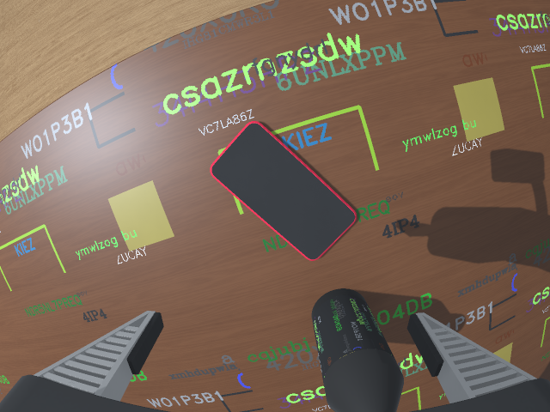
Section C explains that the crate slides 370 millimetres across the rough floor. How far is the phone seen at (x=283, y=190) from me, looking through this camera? 289 millimetres
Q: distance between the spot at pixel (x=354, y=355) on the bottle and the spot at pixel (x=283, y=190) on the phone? 160 millimetres
